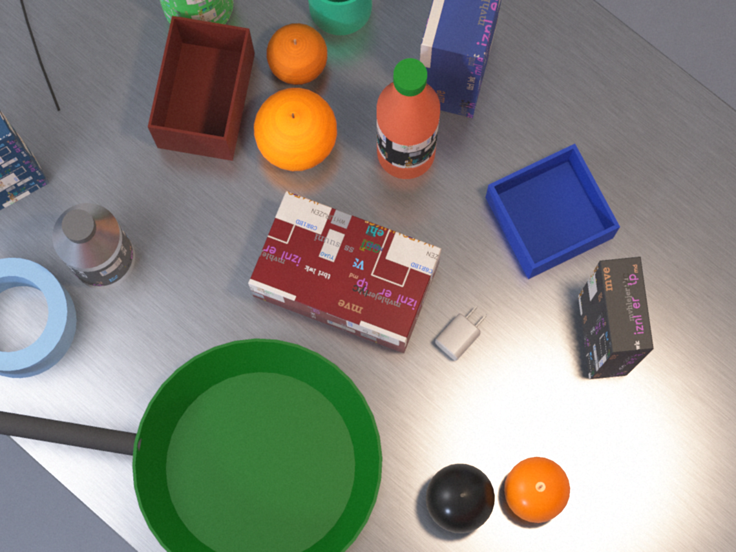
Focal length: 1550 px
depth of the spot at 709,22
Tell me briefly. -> Estimated at 2.63 m.
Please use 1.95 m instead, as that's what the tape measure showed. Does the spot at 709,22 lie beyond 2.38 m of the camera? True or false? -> False
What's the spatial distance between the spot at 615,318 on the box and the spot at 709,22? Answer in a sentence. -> It comes to 1.01 m.
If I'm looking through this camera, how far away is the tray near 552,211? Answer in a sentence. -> The depth is 1.17 m.
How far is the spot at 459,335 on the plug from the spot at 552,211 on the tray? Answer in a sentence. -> I get 0.12 m.
